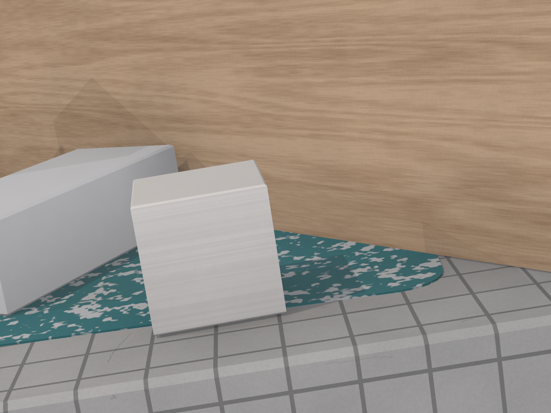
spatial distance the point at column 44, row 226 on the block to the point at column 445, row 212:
13.2 centimetres
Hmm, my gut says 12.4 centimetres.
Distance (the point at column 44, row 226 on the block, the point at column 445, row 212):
13.2 centimetres
